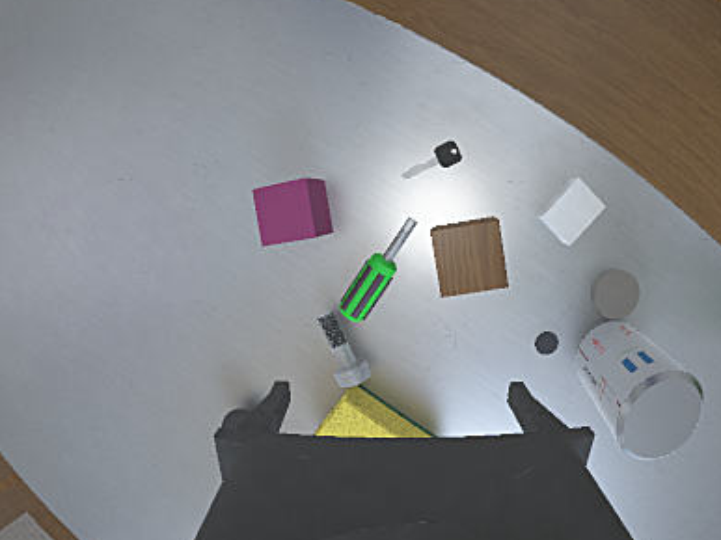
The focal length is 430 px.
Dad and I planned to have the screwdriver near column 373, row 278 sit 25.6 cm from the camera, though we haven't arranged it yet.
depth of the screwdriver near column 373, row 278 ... 33.9 cm
